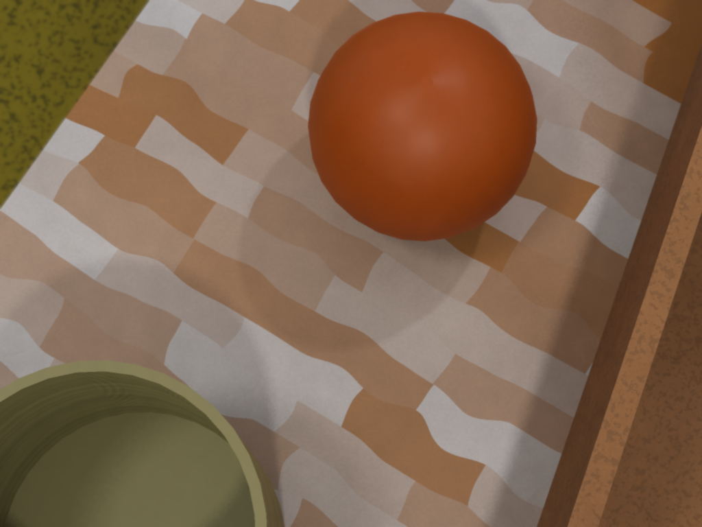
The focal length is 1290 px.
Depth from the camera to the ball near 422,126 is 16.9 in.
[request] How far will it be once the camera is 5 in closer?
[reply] 11.9 in
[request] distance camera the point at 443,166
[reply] 17 in
